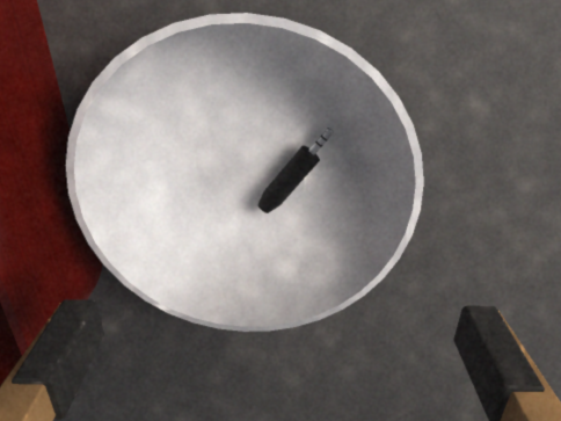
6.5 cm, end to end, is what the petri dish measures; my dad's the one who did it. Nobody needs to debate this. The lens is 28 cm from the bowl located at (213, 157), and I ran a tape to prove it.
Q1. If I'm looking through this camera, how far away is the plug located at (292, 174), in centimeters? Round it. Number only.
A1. 27

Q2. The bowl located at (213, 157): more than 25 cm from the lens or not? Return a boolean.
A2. True

